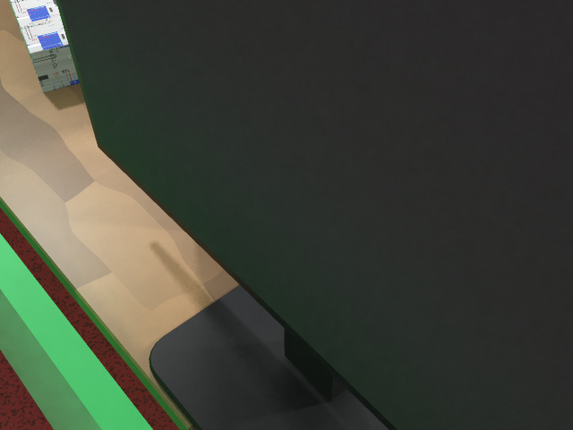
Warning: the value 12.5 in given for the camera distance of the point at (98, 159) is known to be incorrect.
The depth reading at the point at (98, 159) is 28.2 in.
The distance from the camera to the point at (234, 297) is 22.6 in.
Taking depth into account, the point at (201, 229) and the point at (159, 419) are 34.9 in apart.
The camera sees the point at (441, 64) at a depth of 9.1 in.
